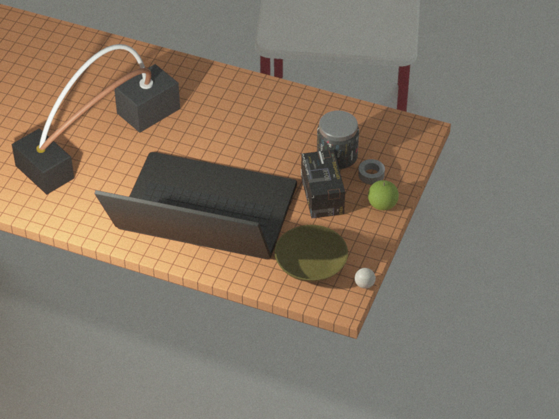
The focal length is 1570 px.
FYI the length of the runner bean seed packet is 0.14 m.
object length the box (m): 0.14
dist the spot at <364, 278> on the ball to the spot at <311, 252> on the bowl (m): 0.14
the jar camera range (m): 3.19
